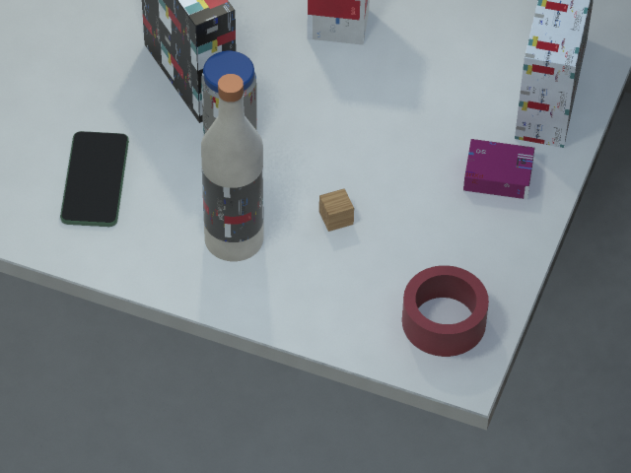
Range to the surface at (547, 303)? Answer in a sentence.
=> Relative to the camera, the surface at (547, 303) sits at a depth of 3.86 m.
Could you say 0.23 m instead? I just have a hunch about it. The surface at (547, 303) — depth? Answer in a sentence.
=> The surface at (547, 303) sits 3.86 m from the camera.
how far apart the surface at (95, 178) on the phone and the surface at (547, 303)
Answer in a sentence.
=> The vector from the surface at (95, 178) on the phone to the surface at (547, 303) has a length of 0.99 m.
